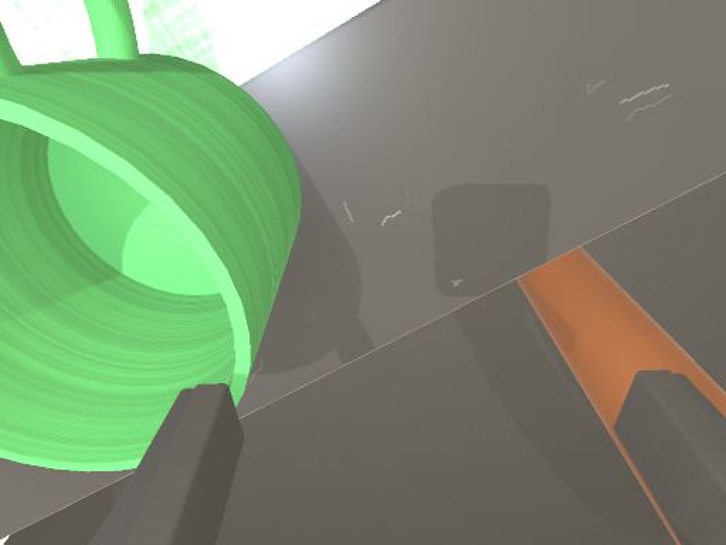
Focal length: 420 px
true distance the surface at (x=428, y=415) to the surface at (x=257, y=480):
58.6 cm.
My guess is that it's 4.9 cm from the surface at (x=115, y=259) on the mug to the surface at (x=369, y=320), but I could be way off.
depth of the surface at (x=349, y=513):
138.4 cm.
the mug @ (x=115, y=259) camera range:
16 cm.
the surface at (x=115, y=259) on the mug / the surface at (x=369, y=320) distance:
10.3 cm.
